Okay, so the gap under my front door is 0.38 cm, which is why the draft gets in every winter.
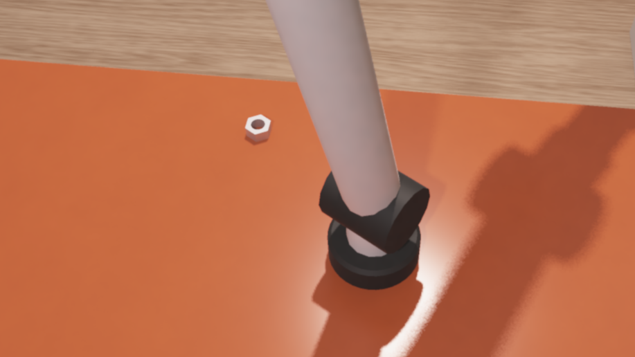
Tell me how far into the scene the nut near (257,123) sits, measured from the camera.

93.5 cm

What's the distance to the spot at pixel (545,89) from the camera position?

195.3 cm

